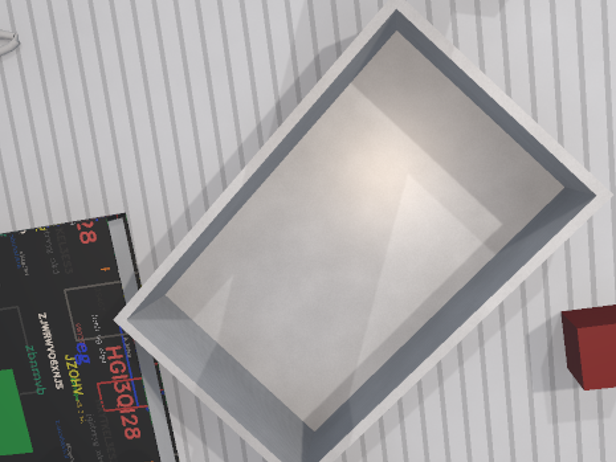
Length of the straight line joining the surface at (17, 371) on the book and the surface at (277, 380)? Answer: About 13.9cm
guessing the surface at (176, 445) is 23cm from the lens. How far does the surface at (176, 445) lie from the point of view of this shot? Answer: About 35.6cm
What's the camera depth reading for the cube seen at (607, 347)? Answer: About 28.6cm
